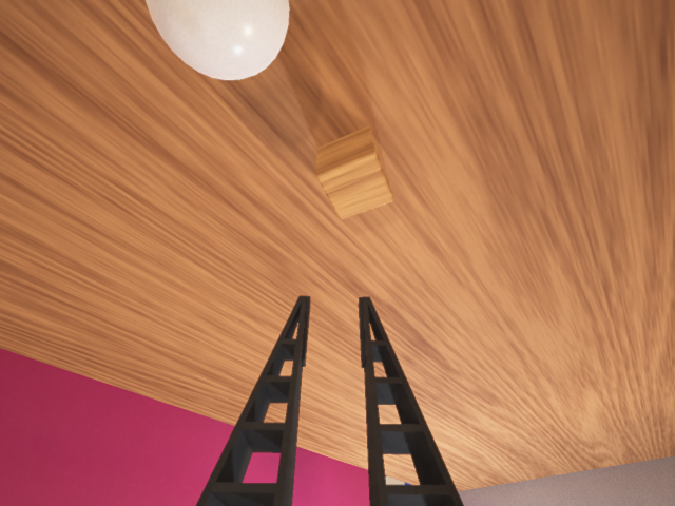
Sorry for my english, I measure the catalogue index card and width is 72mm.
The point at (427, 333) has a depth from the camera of 264mm.
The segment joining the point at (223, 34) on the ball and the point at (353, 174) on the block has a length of 64mm.
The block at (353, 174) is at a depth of 132mm.
